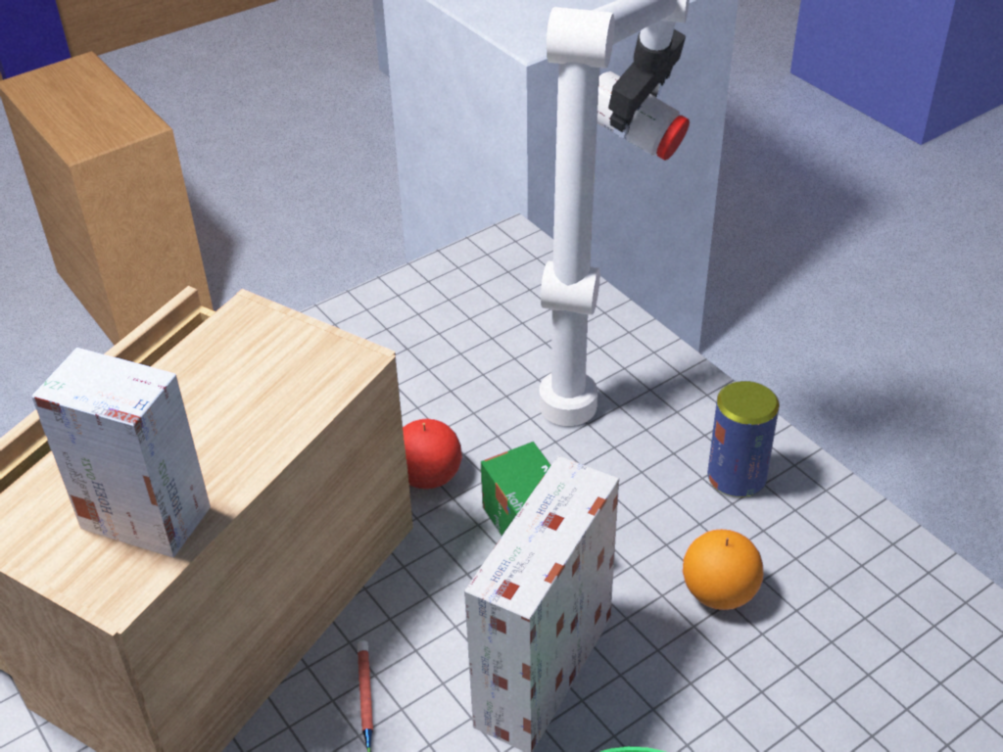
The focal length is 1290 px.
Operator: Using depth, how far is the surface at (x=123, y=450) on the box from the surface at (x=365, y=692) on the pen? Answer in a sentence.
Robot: From the surface at (x=123, y=450) on the box to the surface at (x=365, y=692) on the pen it is 39.3 cm.
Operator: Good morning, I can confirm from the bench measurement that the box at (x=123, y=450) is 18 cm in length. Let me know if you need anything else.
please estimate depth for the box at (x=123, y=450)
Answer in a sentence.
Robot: The camera is separated from the box at (x=123, y=450) by 99.1 cm.
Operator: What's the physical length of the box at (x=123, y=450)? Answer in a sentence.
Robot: The true length of the box at (x=123, y=450), not its pixel size, is 18 cm.
